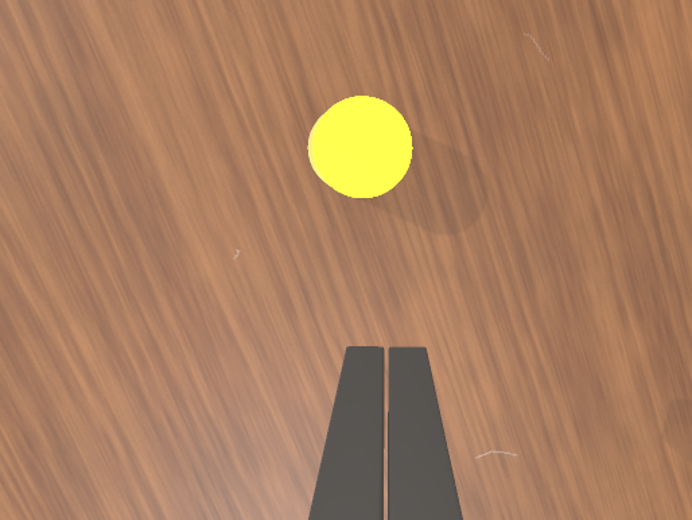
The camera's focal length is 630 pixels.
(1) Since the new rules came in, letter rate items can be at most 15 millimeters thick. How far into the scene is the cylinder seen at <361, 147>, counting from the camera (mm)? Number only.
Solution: 198
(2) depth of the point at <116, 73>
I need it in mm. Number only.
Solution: 222
